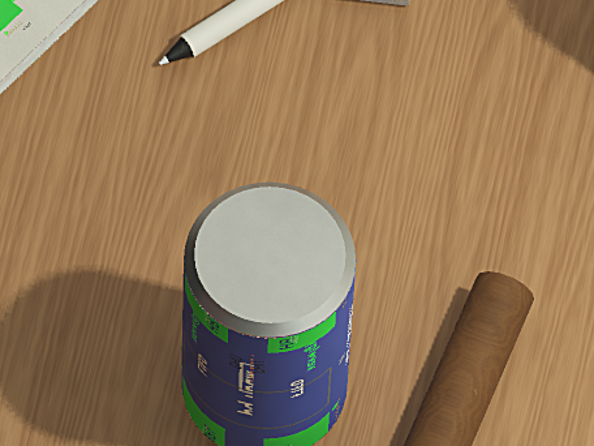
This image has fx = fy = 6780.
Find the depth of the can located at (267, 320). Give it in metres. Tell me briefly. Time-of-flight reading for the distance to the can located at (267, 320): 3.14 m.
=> Based on your figure, 3.14 m.
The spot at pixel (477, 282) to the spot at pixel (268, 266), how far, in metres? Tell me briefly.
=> 0.17 m
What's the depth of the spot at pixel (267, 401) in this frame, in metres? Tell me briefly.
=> 3.21 m.
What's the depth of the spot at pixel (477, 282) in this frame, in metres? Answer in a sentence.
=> The depth is 3.29 m.
